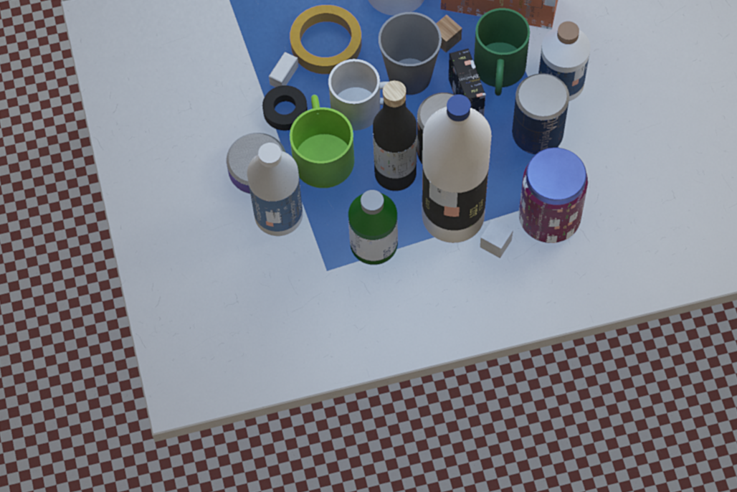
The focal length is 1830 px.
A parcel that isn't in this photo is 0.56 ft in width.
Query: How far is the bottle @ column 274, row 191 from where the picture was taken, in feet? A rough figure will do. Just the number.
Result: 8
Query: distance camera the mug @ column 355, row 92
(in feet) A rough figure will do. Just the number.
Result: 9
